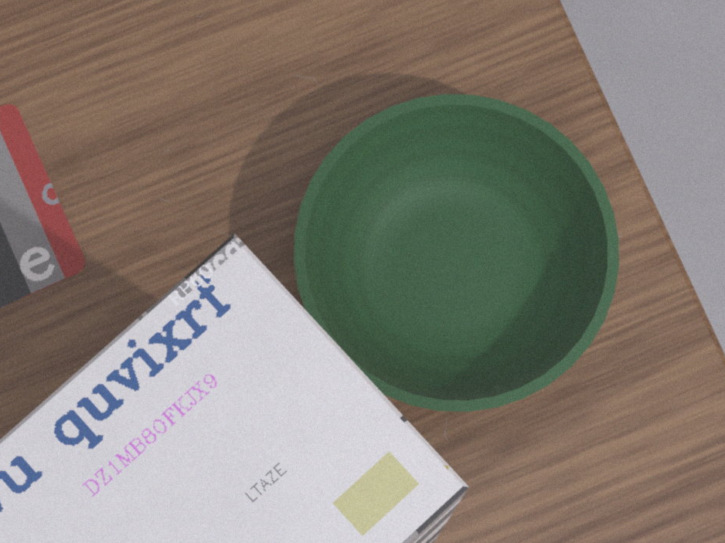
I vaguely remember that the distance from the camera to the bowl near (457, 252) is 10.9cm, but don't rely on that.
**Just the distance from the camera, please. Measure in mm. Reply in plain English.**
The range from the camera to the bowl near (457, 252) is 518 millimetres.

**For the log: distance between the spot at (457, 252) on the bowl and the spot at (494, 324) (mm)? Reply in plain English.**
The distance from the spot at (457, 252) on the bowl to the spot at (494, 324) is 23 millimetres.

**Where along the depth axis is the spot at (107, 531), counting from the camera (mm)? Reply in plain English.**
In camera coordinates, the spot at (107, 531) has a depth of 325 millimetres.

